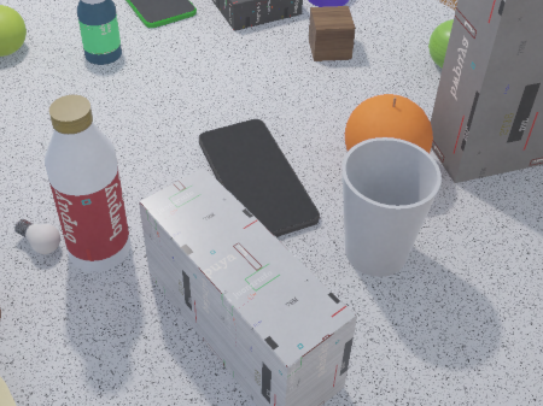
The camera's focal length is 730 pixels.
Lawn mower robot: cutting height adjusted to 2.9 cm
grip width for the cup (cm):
6.8
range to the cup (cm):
62.4
